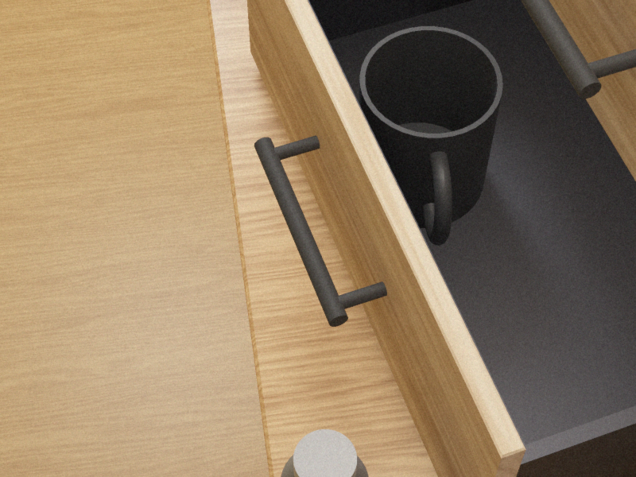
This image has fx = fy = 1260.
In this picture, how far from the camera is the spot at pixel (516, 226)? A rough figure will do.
77 cm
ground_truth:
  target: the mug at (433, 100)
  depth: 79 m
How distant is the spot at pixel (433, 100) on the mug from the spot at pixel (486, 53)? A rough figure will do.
7 cm
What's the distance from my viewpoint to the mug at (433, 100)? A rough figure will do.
It looks closer to 79 cm, so I'd double-check that 79 m.
